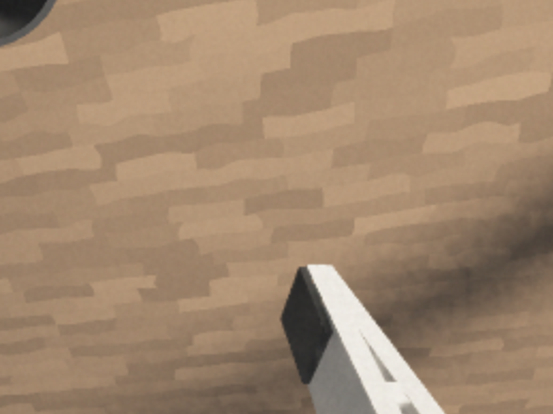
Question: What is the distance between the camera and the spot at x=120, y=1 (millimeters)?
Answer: 322

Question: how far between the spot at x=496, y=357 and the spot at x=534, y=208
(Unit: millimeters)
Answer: 154

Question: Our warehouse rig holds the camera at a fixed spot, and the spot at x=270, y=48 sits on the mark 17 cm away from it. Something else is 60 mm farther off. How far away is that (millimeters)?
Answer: 230

